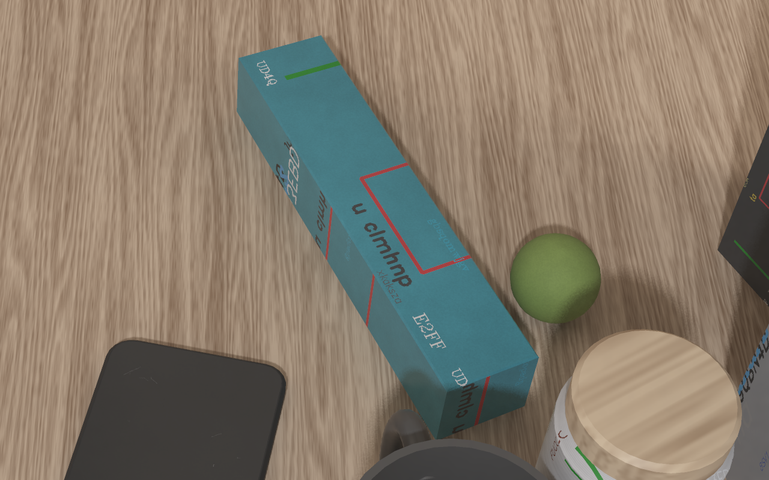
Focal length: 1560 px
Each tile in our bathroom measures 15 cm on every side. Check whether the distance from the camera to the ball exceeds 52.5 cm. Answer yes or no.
Yes
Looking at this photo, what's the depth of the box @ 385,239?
I'd say 66.6 cm.
